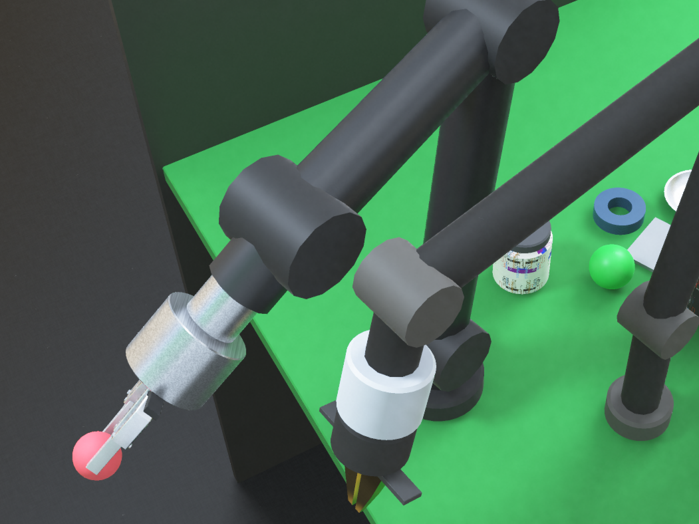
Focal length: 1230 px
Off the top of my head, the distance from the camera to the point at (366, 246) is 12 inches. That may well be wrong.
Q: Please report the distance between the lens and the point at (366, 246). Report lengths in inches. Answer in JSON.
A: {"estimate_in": 64}
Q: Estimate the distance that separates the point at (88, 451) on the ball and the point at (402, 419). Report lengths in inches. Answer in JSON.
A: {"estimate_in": 11}
